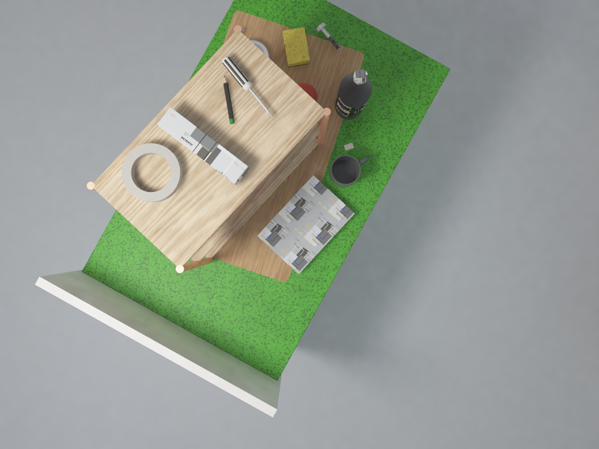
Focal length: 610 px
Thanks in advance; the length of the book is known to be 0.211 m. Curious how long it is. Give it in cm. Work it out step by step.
Physical span = 21.1 cm (given)
Answer: 21.1 cm
